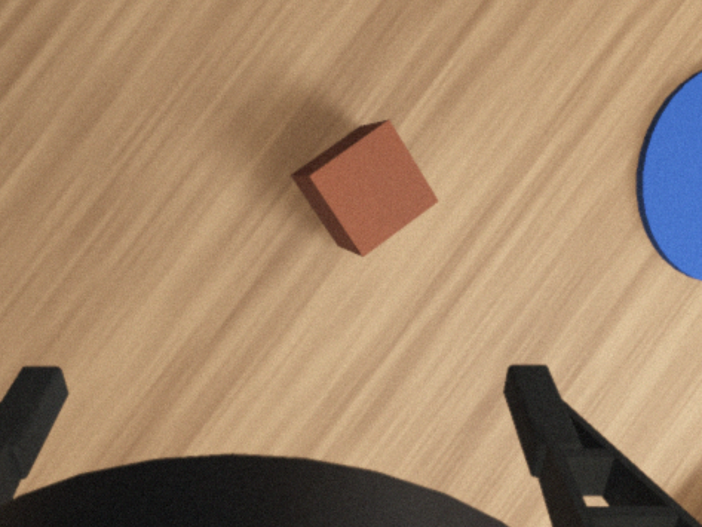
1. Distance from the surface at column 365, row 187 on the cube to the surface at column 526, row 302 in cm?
9.3 cm
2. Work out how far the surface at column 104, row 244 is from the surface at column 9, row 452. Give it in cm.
10.8 cm
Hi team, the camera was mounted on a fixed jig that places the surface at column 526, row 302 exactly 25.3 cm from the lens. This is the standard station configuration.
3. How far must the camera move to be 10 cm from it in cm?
15.3 cm
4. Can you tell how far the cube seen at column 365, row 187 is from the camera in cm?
19.8 cm
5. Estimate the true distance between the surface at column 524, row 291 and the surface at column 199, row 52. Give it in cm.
14.6 cm
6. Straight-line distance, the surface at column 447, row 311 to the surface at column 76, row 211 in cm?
13.3 cm
